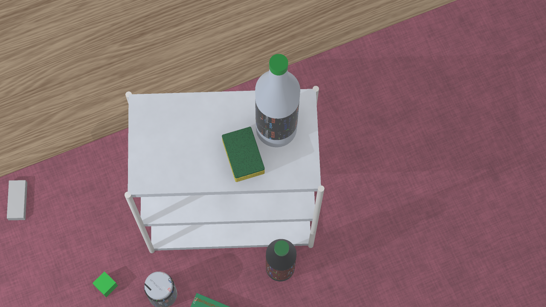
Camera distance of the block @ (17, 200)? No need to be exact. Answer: 2.3 m
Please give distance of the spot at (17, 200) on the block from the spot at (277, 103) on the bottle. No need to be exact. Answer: 0.8 m
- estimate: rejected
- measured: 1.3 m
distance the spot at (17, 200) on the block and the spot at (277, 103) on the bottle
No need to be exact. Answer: 1.3 m
